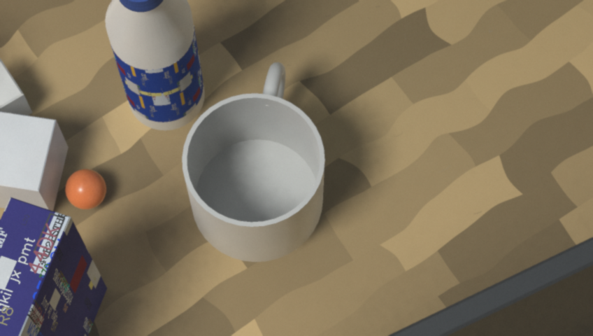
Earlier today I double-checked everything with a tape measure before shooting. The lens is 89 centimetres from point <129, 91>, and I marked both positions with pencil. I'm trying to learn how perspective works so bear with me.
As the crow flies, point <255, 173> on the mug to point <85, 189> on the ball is 12 centimetres.
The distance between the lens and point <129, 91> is 89 centimetres.
